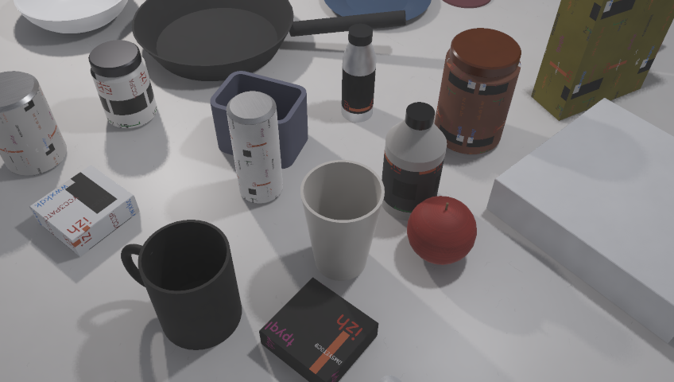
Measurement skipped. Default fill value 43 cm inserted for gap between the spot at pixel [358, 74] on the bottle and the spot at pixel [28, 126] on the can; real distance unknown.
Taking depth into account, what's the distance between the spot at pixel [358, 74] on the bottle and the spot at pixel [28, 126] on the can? around 39.6 cm
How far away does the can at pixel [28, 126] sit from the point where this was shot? around 70.8 cm
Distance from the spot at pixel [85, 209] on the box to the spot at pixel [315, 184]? around 26.9 cm
